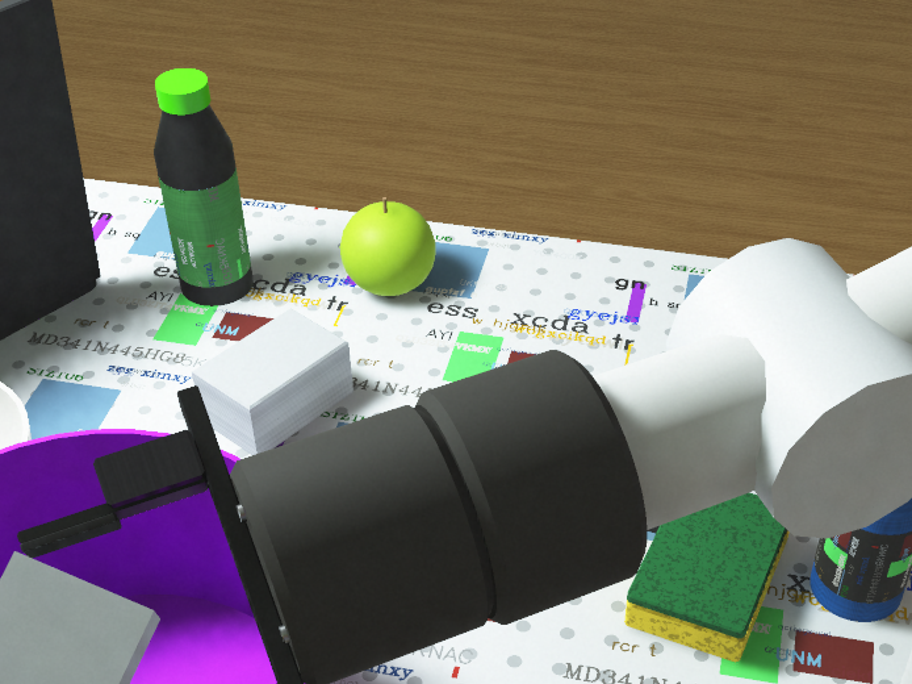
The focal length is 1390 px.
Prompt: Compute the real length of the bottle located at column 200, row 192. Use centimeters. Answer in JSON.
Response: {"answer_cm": 15}

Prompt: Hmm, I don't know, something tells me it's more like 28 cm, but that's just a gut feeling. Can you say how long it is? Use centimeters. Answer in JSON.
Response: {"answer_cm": 15}

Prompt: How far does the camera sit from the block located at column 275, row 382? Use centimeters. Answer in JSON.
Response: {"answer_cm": 77.4}

